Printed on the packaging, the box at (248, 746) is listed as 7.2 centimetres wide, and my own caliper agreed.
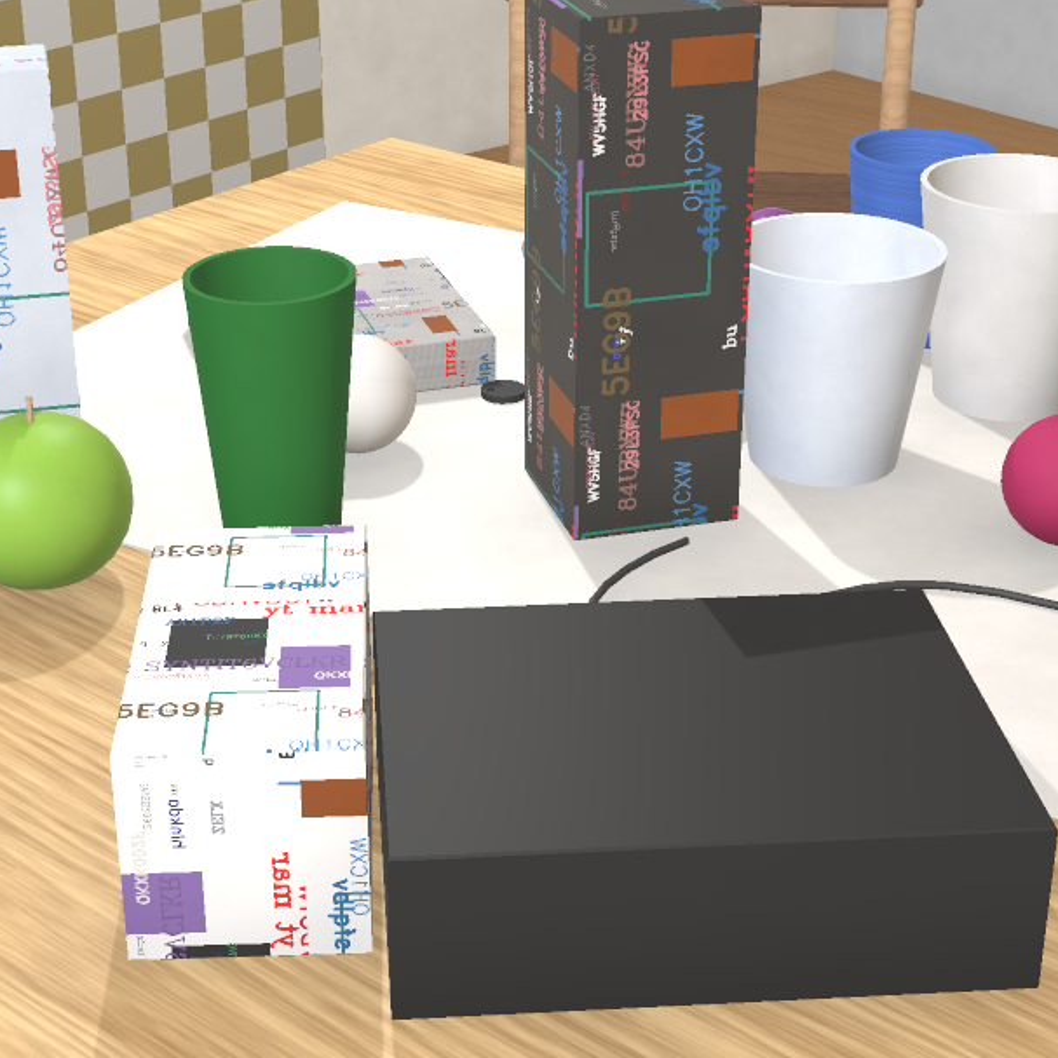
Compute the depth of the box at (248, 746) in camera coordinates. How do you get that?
Physical span = 7.2 cm (given)
Edge pixels: (111, 746), (371, 739)
Span in pixels = √((371 - 111)² + (746 - 739)²) = 260 px
Focal length ≈ 2100 px
Distance = focal length · physical span / span in pixels = 2100 · 7.2 / 260 = 58.2 cm
